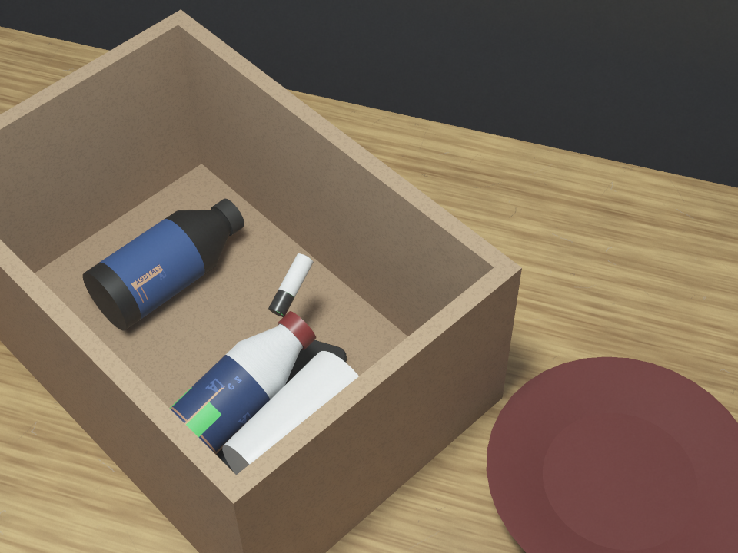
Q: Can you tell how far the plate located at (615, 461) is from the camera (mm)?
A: Close to 934 mm.
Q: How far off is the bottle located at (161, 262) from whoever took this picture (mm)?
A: The depth is 991 mm.
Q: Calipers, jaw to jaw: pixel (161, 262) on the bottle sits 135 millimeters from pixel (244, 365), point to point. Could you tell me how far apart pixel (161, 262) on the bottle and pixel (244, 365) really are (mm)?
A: You said it's 135 mm.
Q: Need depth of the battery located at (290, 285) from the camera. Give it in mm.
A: 941 mm from the camera.
